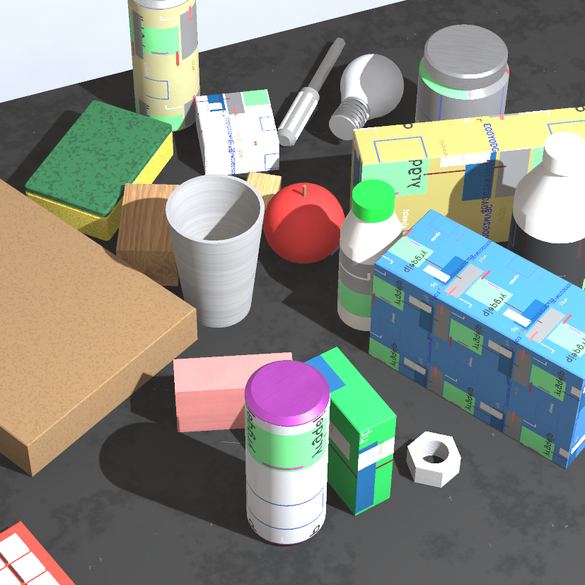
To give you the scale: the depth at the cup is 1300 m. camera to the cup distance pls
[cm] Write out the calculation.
1300 m can't be right, so I'll go by the picture.
True size ≈ 11.3 cm
Opposite edges: (198, 323), (220, 174)
Apparent size = √((220 - 198)² + (323 - 174)²) = 151 px
Focal length ≈ 1800 px
Distance from the camera = focal length · true size / apparent size = 1800 · 11.3 / 151 = 134.7 cm
